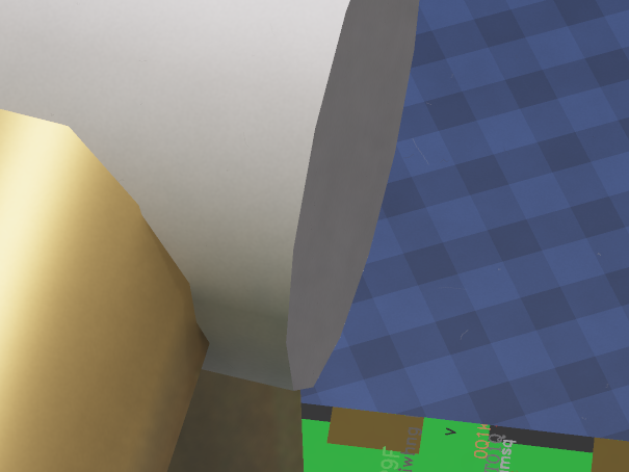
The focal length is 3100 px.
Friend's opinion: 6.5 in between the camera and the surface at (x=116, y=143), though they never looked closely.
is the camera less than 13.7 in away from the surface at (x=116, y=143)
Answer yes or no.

no

